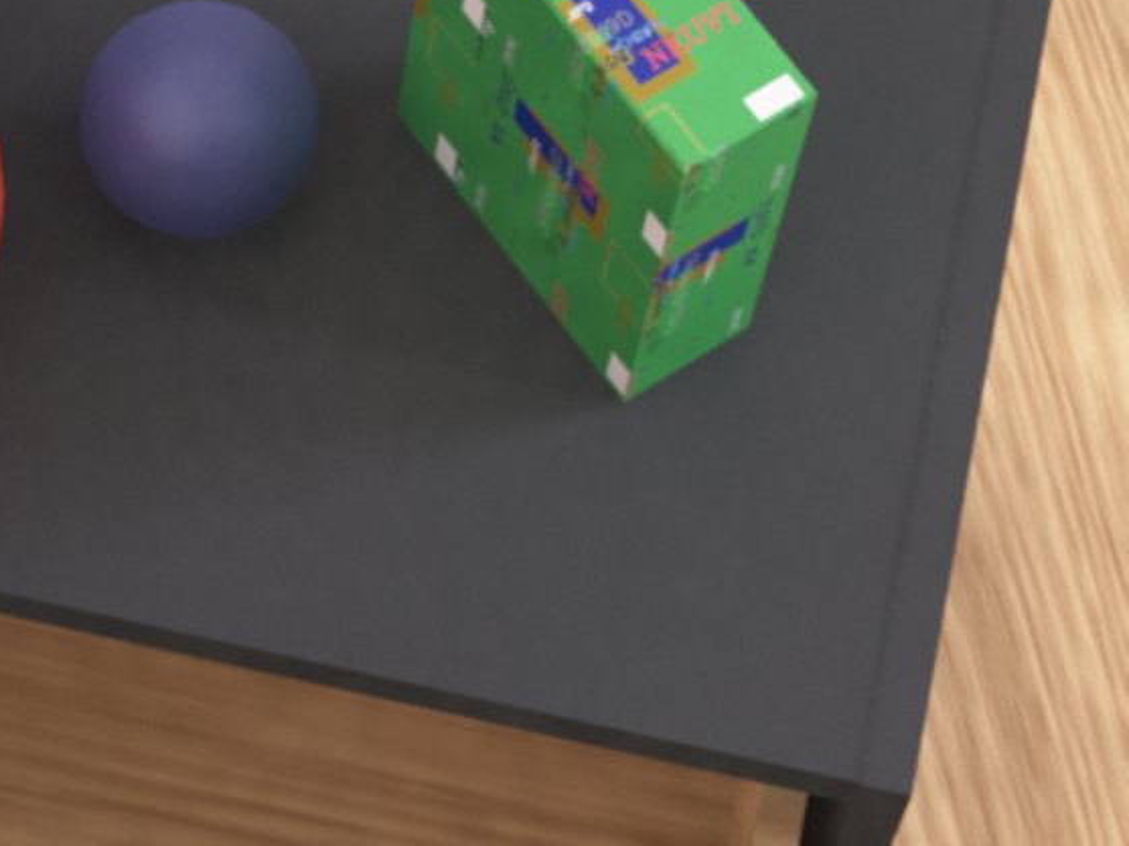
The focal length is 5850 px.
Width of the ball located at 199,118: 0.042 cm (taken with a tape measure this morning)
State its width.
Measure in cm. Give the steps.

0.042 cm can't be right, so I'll go by the picture.
Distance ≈ 103.0 cm
Opposite edges: (115, 202), (283, 35)
Apparent span = √((283 - 115)² + (202 - 35)²) = 237 px
Actual span = distance · apparent span / focal length = 103.0 · 237 / 5850 = 4.2 cm
